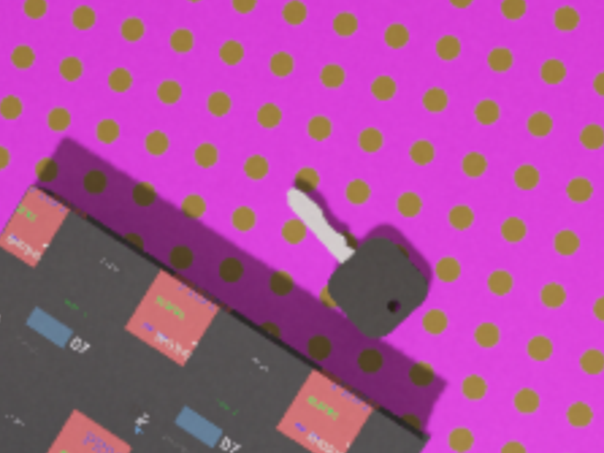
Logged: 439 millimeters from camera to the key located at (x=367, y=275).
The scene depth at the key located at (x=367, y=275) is 439 millimeters.
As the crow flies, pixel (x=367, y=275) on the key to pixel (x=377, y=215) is 23 millimeters.
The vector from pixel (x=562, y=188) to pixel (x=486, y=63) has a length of 55 millimeters.
